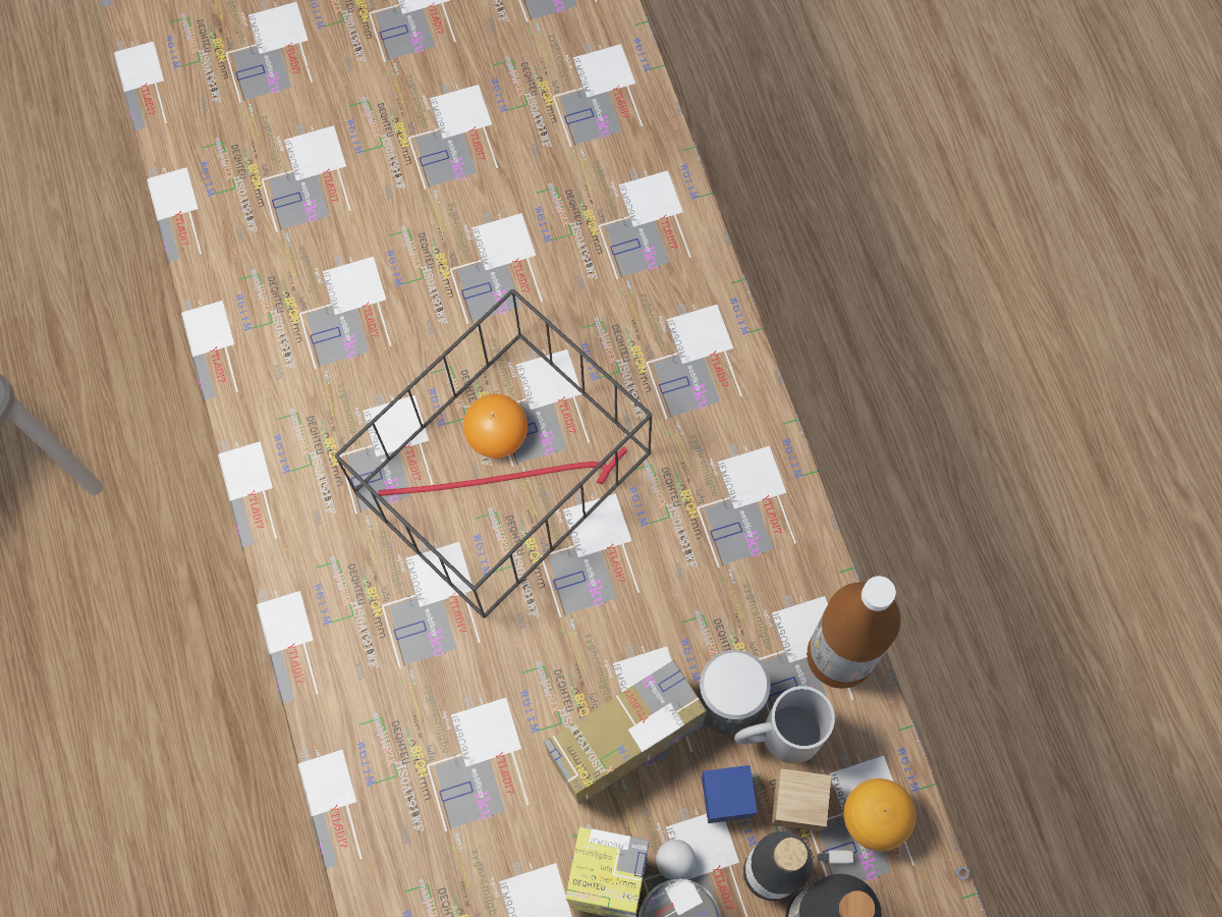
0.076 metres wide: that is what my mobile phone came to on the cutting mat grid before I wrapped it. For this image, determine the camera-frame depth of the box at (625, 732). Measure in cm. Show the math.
Actual span ≈ 7.5 cm
Opposite edges: (607, 702), (645, 761)
Span in the image = √((645 - 607)² + (761 - 702)²) = 70 px
Focal length ≈ 1650 px
Distance = focal length × actual span / span in the image = 1650 × 7.5 / 70 = 176.8 cm
